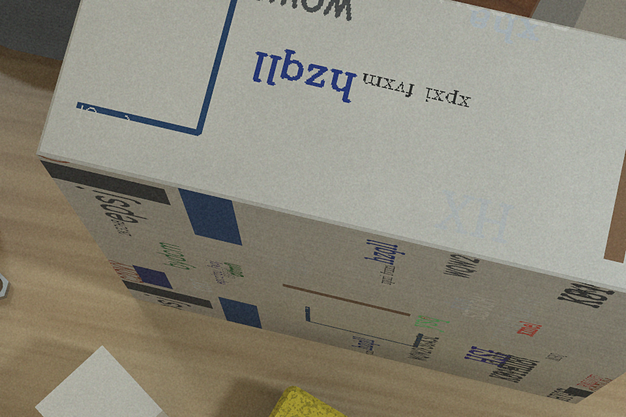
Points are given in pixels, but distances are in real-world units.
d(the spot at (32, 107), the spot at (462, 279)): 251mm
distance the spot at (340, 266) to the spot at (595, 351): 85mm
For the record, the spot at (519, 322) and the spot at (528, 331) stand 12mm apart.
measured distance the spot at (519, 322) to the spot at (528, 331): 12mm
